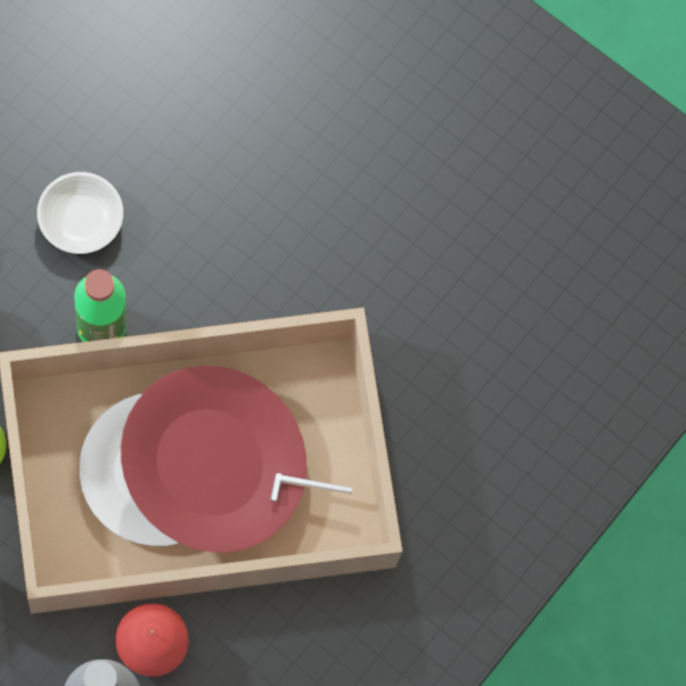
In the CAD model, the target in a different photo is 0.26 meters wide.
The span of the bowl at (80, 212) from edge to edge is 0.09 meters.
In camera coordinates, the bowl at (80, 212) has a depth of 3 meters.
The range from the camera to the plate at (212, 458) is 2.9 meters.
